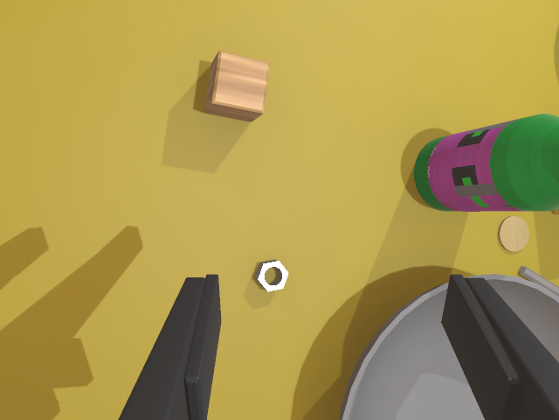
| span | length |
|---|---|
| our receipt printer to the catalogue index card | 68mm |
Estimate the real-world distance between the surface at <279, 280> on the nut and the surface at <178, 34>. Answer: About 150mm.
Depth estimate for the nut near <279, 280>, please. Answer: About 286mm.
